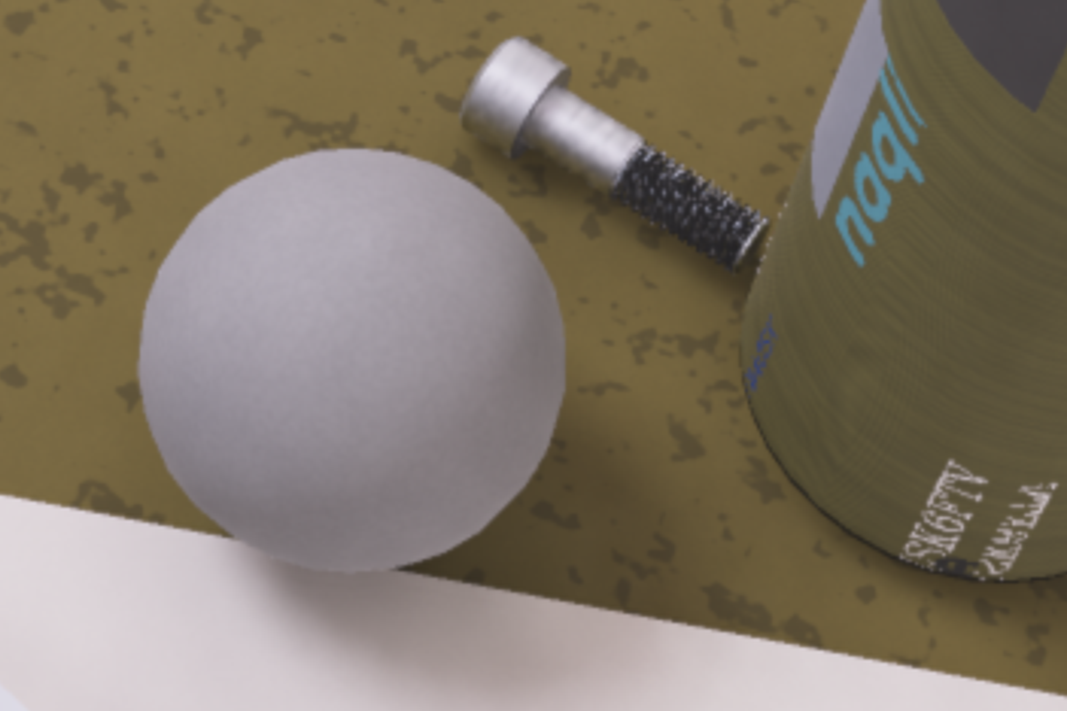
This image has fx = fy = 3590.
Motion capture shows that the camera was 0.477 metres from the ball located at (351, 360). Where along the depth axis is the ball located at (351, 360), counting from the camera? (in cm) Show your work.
Distance from the camera = 47.7 cm (your figure)
So the depth is 47.7 cm.
